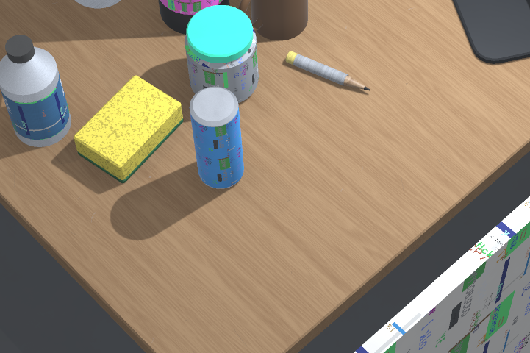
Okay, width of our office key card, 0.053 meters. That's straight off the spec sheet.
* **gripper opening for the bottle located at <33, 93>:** 0.07 meters
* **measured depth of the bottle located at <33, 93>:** 1.5 meters
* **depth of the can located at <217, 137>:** 1.46 meters
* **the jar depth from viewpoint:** 1.53 meters
